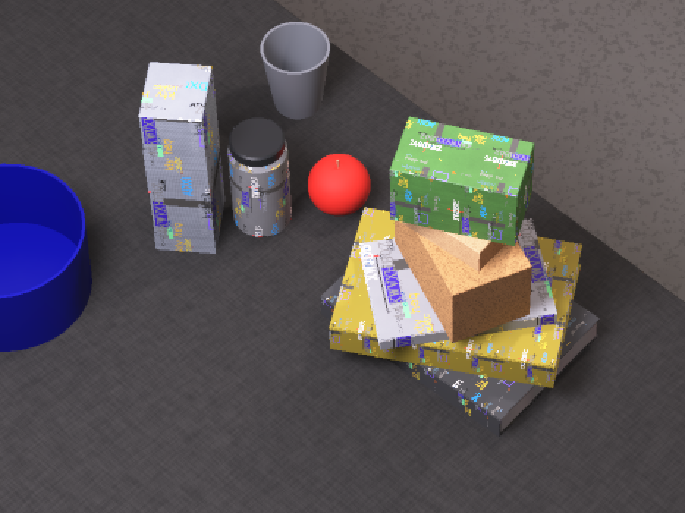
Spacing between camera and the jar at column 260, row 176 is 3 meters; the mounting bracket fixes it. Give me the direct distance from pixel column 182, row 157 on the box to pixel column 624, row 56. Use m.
1.45 meters
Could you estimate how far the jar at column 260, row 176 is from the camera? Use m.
3 meters
